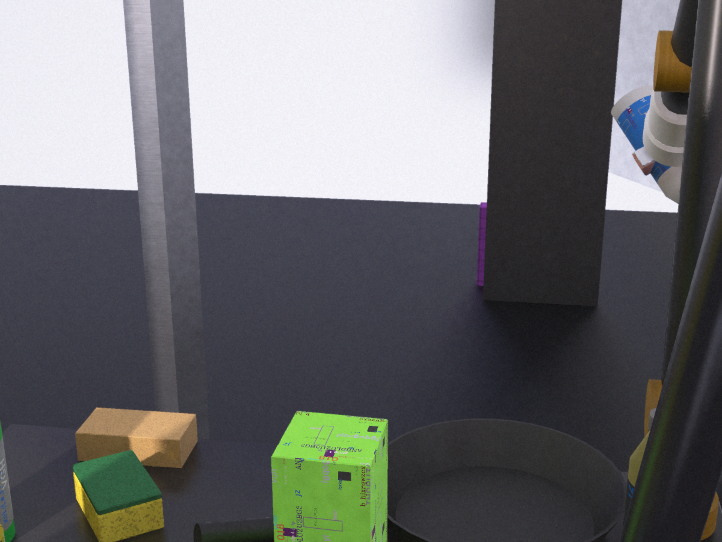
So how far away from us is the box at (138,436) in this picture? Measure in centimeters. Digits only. 105.3
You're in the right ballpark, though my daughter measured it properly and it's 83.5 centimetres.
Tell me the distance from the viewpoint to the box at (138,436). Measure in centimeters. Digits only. 83.5
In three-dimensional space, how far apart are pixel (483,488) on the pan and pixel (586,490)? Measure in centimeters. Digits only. 8
